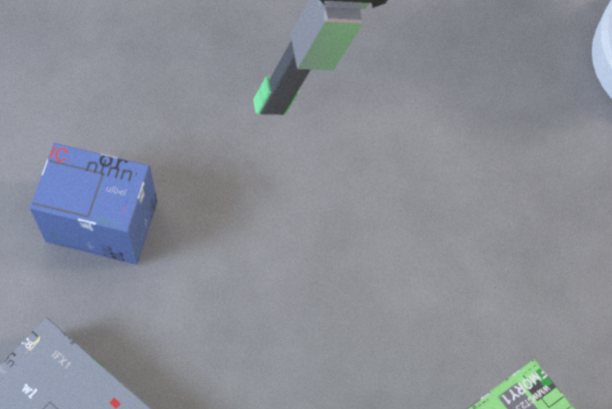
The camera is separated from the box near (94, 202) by 78.4 centimeters.
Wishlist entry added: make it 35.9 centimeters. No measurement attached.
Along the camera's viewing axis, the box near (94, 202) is 78.4 centimeters out.
